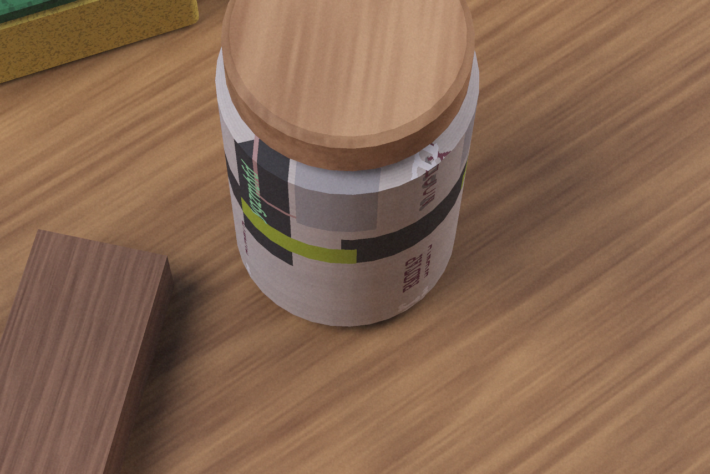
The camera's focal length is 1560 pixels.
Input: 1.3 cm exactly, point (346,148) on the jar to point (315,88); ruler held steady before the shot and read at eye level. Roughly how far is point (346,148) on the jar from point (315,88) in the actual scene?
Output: 1.3 cm
